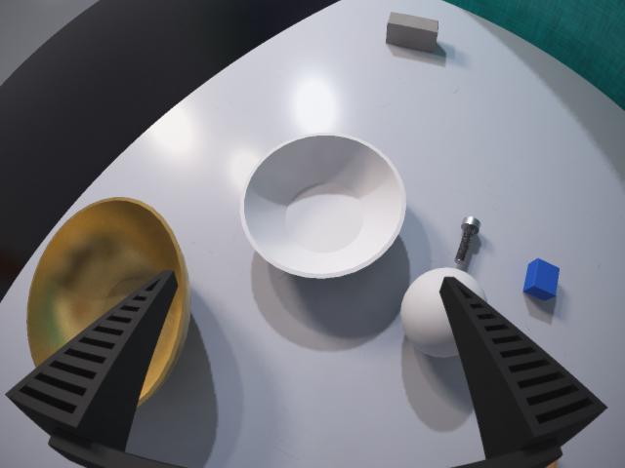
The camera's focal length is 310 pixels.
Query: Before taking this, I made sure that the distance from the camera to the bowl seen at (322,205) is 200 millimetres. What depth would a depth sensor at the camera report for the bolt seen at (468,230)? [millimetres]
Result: 178 millimetres
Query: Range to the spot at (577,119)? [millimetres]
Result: 218 millimetres
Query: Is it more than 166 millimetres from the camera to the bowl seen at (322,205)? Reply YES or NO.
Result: YES
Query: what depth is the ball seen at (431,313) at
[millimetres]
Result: 130 millimetres
